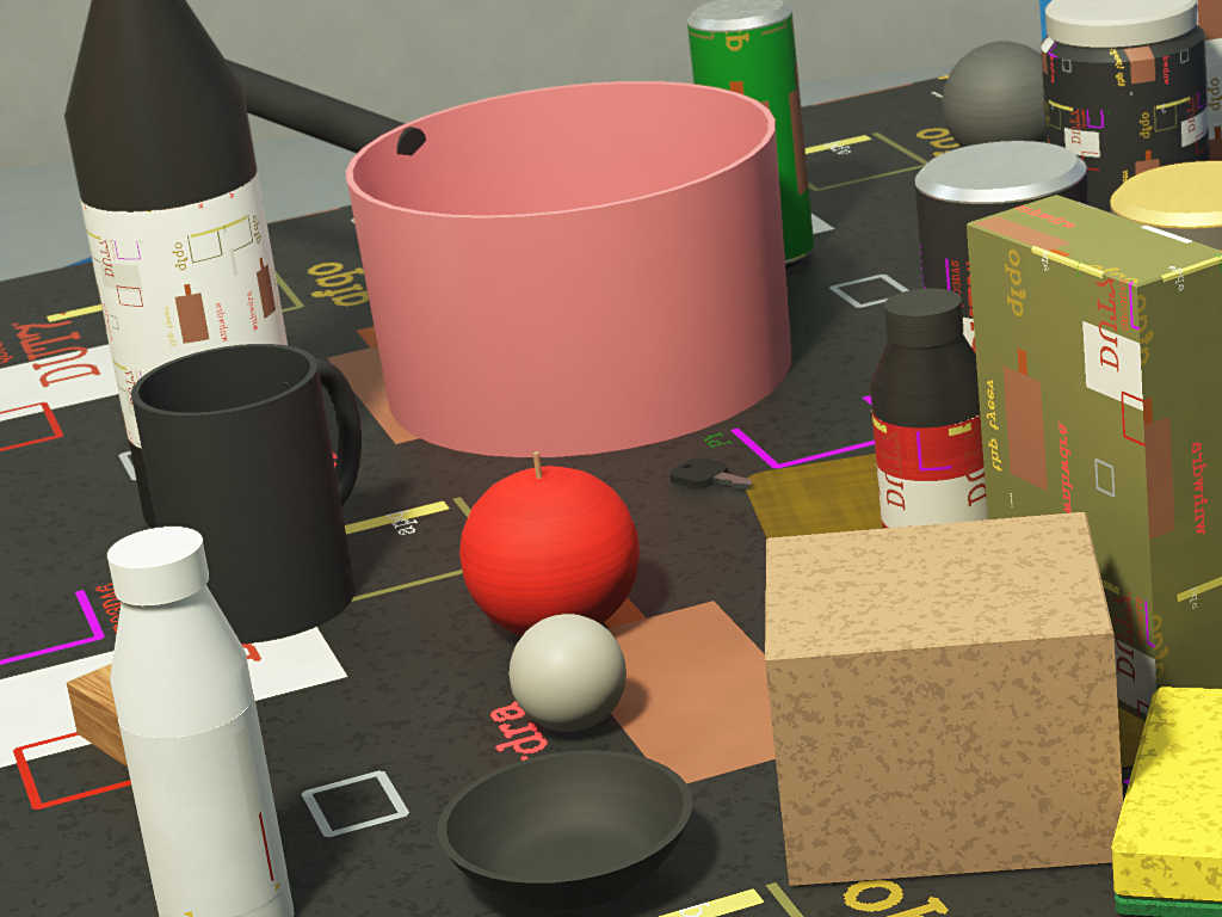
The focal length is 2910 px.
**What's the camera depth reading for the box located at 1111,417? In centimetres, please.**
~98.4 centimeters

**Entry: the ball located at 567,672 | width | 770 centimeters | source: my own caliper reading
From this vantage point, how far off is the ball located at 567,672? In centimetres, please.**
~104.1 centimeters

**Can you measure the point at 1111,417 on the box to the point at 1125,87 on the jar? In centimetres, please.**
~49.8 centimeters

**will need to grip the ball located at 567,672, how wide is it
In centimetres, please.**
770 centimeters can't be right. It looks like about 4.2 centimeters.

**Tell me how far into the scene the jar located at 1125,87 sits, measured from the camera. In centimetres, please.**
~144.4 centimeters

